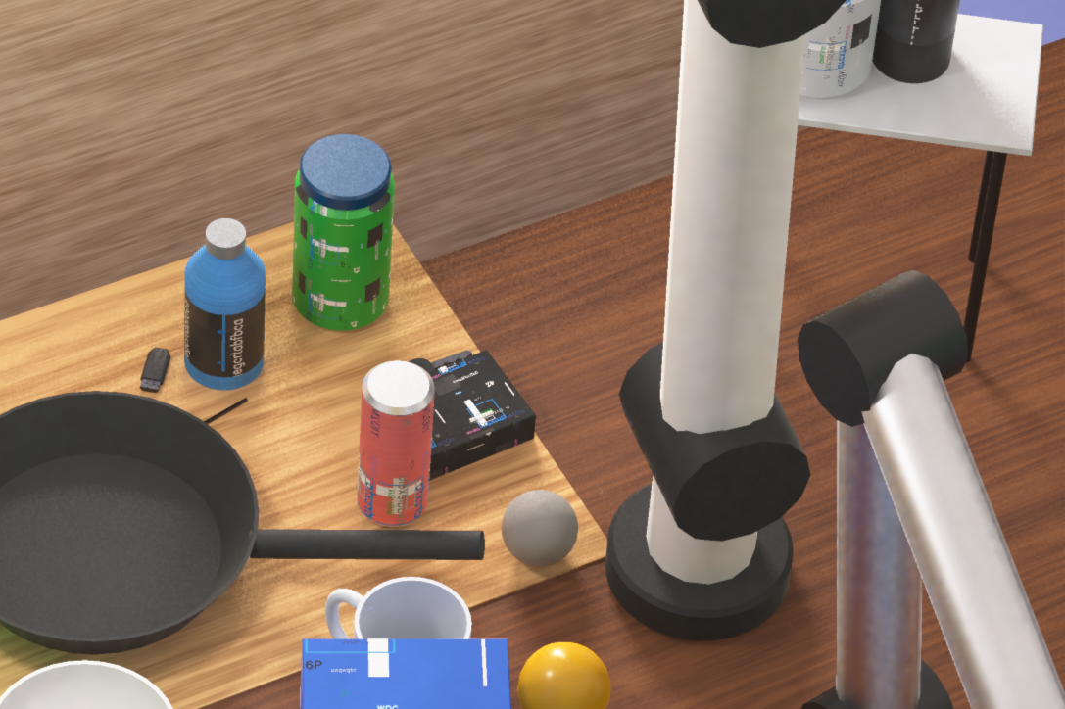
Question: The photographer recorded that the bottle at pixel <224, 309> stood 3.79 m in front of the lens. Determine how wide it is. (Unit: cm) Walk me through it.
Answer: Distance = 379.0 cm, as given
Endpoints: (184, 304), (265, 304)
Size in the image = 265 − 184 = 81 px
Focal length ≈ 5020 px
Actual size = distance × size in the image / focal length = 379.0 × 81 / 5020 = 6.1 cm
